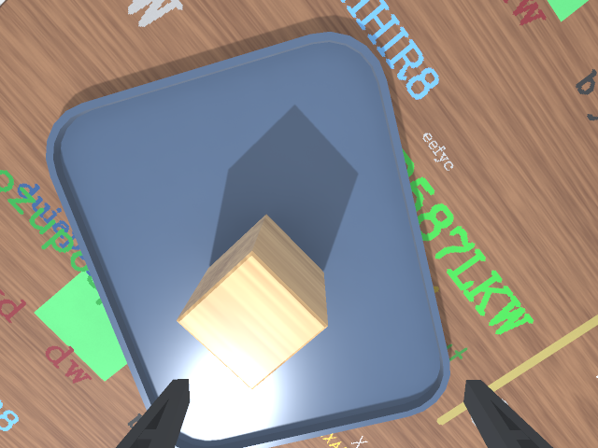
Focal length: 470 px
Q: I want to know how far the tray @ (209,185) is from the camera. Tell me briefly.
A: Relative to the camera, the tray @ (209,185) sits at a depth of 28 cm.
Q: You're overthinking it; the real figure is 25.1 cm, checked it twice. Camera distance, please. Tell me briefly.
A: The distance between the lens and the tray @ (209,185) is 25.1 cm.
